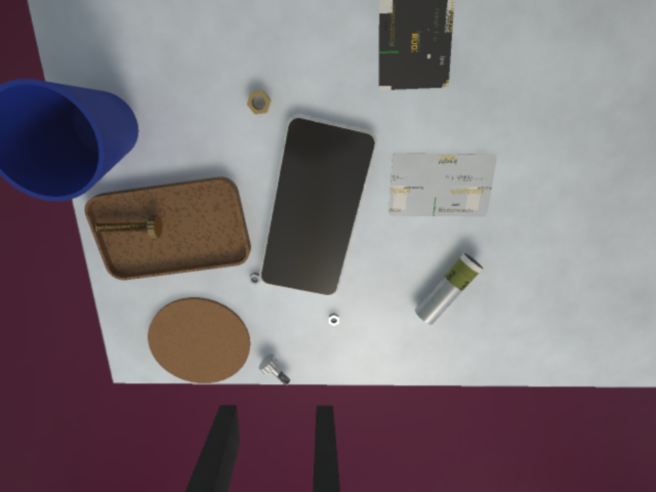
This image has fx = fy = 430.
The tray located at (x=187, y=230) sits 37.1 centimeters from the camera.
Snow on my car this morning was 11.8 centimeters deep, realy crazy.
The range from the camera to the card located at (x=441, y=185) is 36 centimeters.
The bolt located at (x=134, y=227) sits 35.6 centimeters from the camera.
